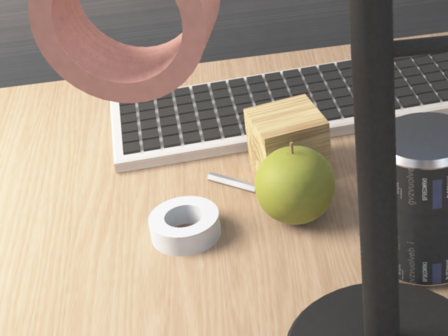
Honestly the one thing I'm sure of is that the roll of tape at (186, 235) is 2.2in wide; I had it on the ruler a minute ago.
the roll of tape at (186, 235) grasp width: 2.2in
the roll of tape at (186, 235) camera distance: 29.5in
